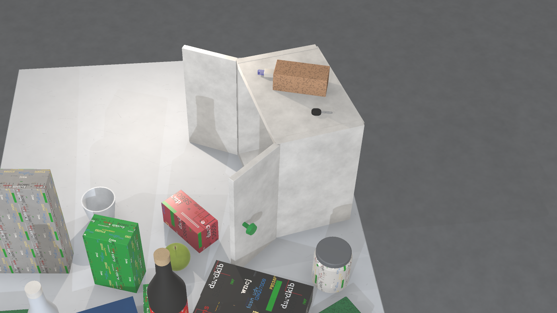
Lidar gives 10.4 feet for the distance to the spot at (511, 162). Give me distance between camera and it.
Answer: 10.4 feet
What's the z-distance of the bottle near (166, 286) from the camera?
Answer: ~4.6 feet
